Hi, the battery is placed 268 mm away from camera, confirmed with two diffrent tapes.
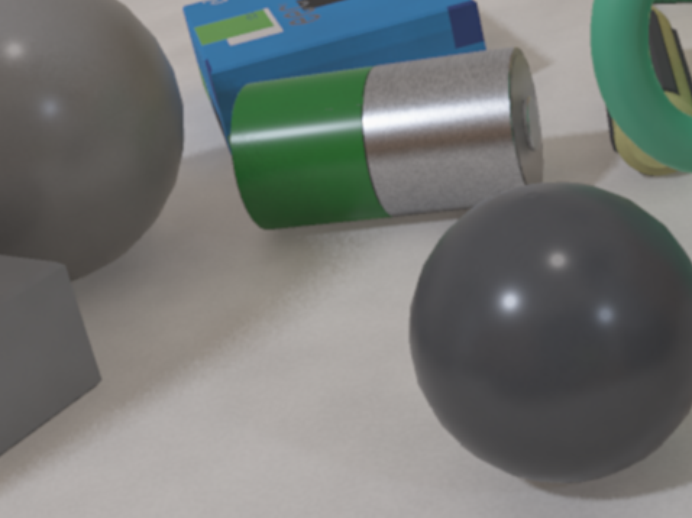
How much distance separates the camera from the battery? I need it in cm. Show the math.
Depth = 26.8 cm (from the question)
There's nothing to calculate: the depth is 26.8 cm.
